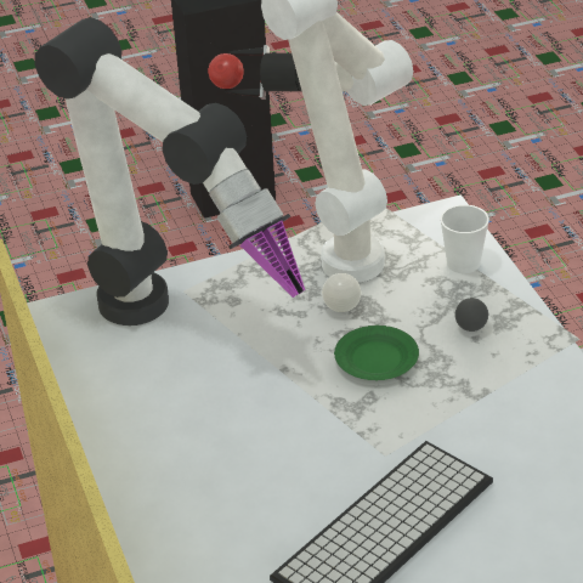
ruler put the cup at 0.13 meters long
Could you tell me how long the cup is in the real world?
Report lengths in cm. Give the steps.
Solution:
Actual span ≈ 13.0 cm (from the question)
There's nothing to calculate: the length is 13.0 cm.
